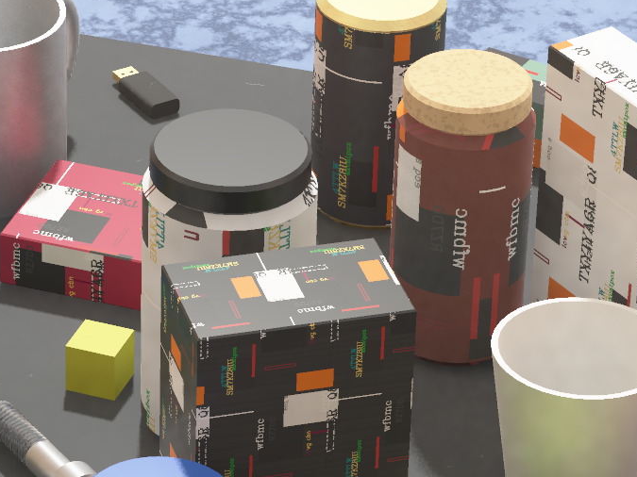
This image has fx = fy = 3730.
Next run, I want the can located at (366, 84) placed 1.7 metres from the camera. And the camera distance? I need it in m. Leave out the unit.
1.87
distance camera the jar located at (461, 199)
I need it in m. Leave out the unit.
1.75
